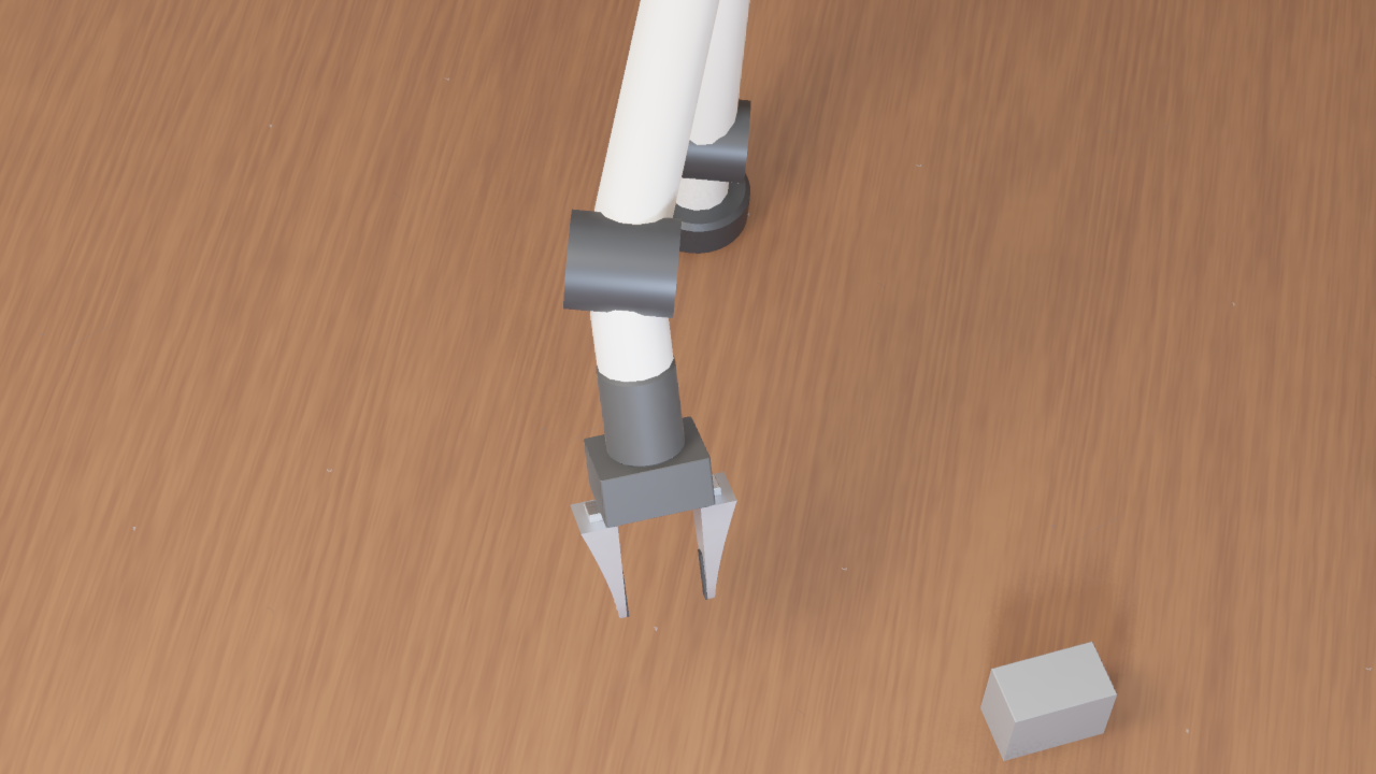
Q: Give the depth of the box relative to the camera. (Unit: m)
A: 2.13 metres.
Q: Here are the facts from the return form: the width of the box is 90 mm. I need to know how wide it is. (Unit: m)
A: 0.09 metres.
